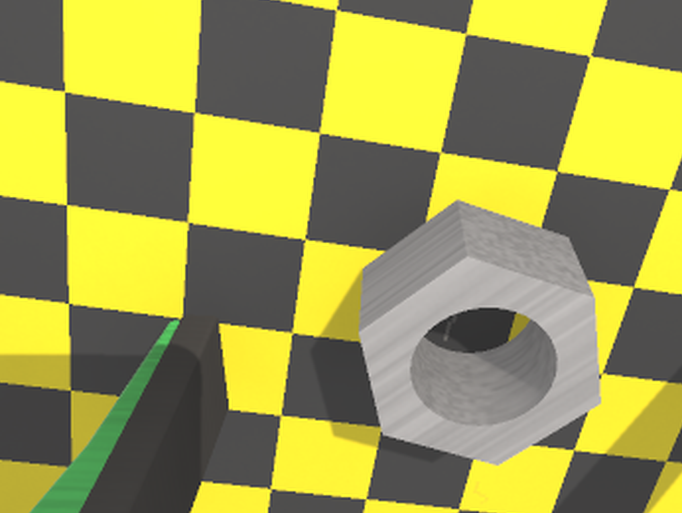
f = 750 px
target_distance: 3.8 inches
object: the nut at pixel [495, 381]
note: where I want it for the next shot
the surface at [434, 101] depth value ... 4 inches.
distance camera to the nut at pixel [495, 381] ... 4.6 inches.
